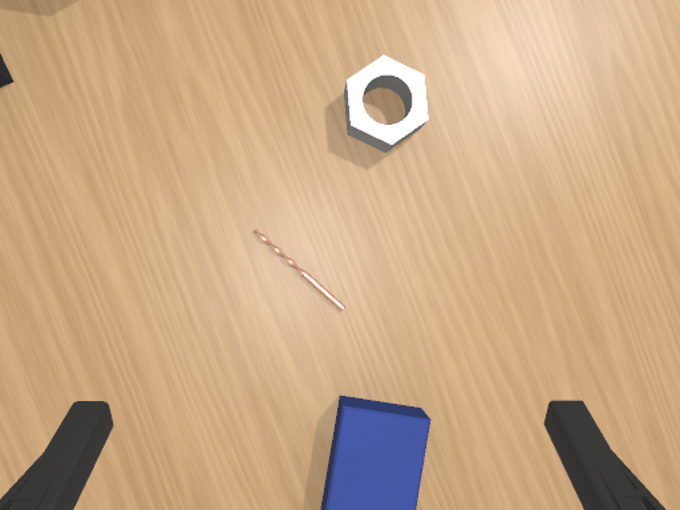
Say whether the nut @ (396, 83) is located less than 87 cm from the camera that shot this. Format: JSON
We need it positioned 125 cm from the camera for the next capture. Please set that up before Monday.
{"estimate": true}
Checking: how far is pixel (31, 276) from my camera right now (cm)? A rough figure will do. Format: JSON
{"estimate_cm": 28}
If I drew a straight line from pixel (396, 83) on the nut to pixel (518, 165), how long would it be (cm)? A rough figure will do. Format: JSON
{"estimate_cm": 8}
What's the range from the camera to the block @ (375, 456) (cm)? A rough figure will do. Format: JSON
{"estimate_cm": 27}
